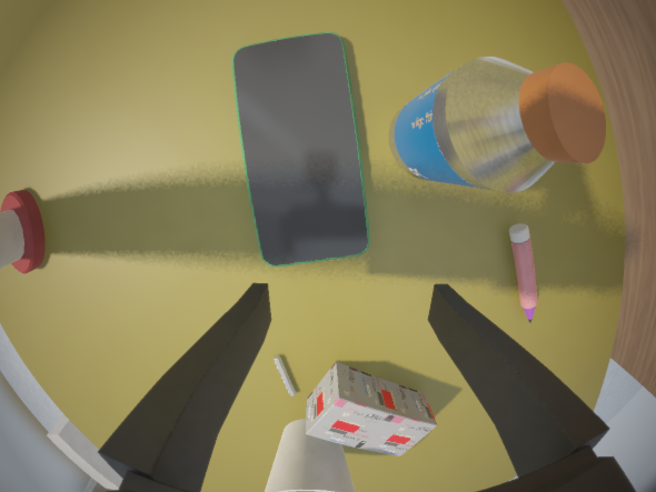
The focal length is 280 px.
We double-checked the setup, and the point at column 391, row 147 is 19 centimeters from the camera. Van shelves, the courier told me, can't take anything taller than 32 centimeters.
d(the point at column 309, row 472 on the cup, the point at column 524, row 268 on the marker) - 27.2 centimeters
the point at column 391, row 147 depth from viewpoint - 19 centimeters
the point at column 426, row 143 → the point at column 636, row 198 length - 60.7 centimeters
